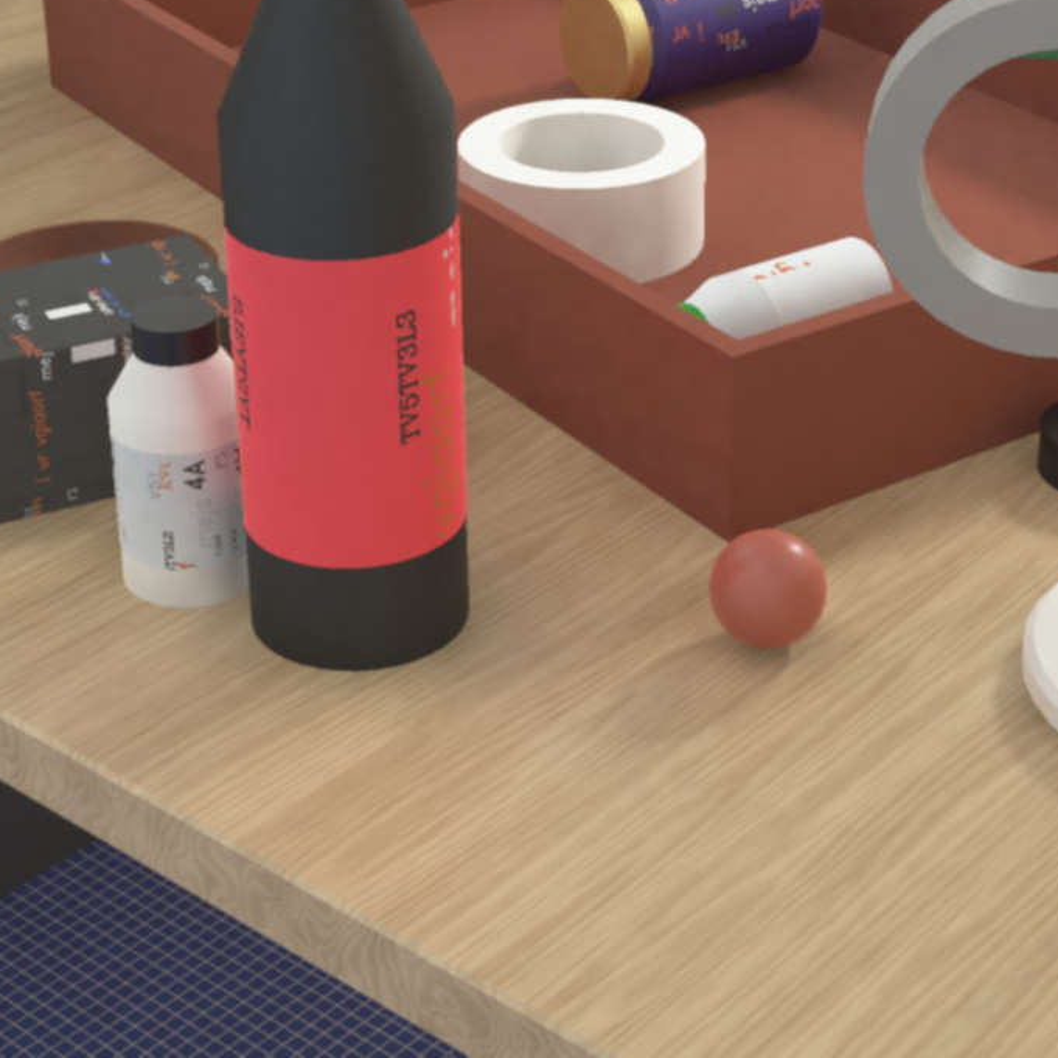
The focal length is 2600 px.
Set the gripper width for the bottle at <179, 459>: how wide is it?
Probably around 44mm.

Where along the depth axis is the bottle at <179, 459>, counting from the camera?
887mm, roughly.

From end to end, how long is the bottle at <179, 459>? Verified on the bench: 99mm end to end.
99mm.

